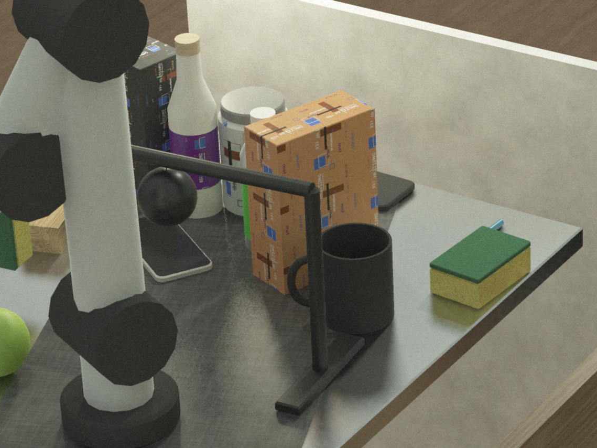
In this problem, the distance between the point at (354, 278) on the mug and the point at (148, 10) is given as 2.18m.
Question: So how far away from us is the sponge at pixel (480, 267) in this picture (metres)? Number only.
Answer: 2.33

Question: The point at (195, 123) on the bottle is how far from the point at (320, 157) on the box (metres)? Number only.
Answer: 0.17

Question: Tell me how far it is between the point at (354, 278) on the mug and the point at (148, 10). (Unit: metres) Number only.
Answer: 2.18

